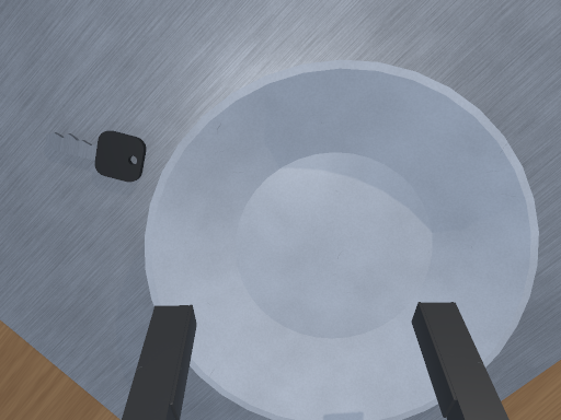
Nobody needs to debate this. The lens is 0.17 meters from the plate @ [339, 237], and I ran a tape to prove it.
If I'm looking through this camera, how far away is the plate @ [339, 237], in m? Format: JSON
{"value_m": 0.17}

